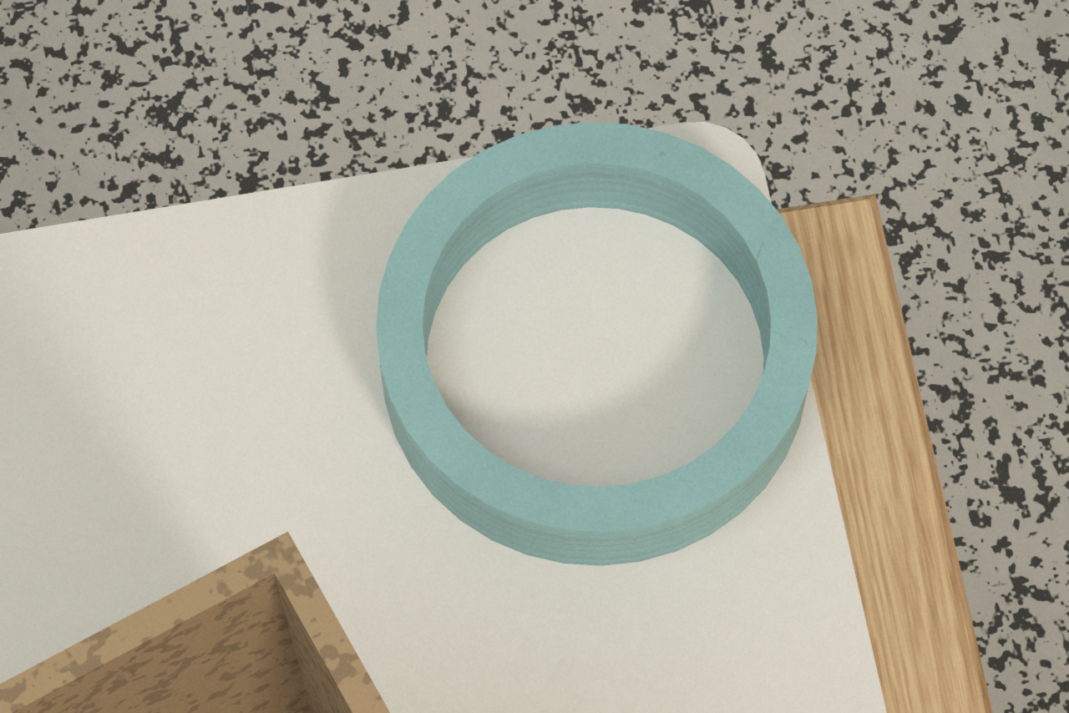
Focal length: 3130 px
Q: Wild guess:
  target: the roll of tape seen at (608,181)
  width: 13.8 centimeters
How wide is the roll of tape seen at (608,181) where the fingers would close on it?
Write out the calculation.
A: Depth: about 67.9 cm
Endpoints: (379, 295), (807, 391)
Span in the image = sqrt((807 - 379)^2 + (391 - 295)^2) = 439 px
True span = depth * span in the image / focal length = 67.9 * 439 / 3130 = 9.5 cm
